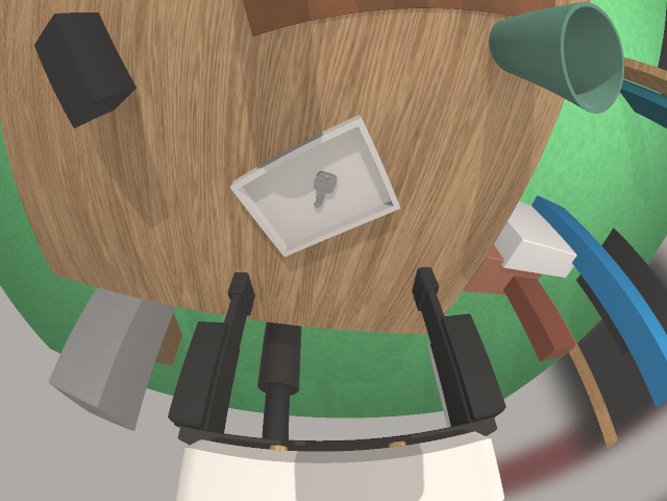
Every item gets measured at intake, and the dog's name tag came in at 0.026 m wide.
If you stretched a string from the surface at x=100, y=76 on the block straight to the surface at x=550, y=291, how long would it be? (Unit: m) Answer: 2.795 m.
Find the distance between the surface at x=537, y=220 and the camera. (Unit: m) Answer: 1.093 m.
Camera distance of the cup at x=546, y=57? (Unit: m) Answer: 0.095 m.
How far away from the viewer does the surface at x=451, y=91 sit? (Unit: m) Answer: 0.187 m.
